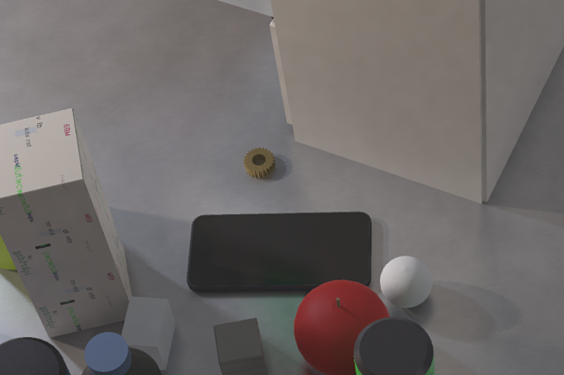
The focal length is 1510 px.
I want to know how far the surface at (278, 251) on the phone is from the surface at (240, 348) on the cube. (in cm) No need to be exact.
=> Approximately 11 centimetres
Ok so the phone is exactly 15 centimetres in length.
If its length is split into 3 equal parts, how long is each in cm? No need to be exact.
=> 5 centimetres
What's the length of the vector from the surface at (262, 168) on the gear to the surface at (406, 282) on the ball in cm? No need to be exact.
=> Approximately 18 centimetres
